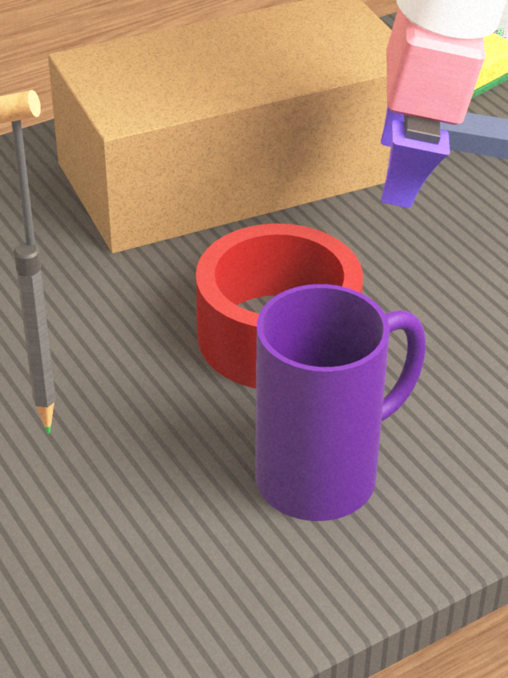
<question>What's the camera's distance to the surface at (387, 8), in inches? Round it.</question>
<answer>107 in</answer>
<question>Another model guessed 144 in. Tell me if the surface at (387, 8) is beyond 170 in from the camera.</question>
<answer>no</answer>
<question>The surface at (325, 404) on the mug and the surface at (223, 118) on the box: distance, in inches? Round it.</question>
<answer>10 in</answer>
